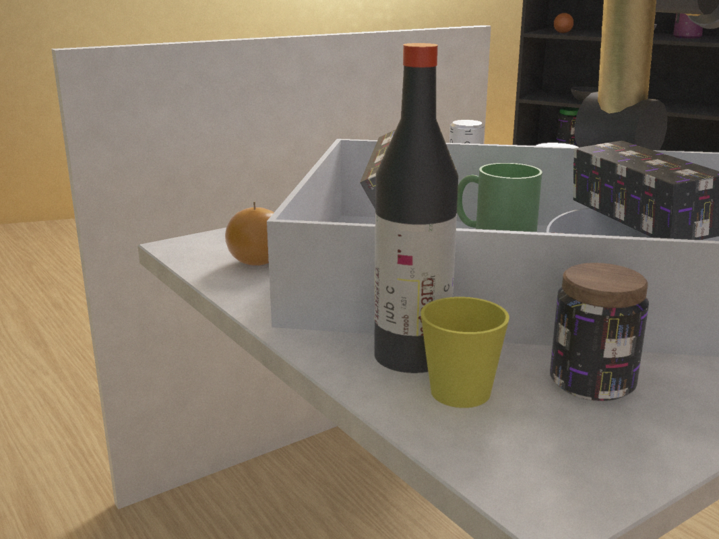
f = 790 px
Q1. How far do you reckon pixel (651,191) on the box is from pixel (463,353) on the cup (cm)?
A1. roughly 35.8 cm

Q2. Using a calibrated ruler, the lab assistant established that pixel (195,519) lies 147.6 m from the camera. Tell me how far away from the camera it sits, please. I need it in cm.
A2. 147.6 m can't be right. It looks like about 147.6 cm.

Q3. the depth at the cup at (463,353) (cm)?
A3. roughly 66.8 cm

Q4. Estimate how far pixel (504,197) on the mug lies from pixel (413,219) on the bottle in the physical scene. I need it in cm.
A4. roughly 34.4 cm

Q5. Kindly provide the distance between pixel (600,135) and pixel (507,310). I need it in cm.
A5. roughly 49.8 cm

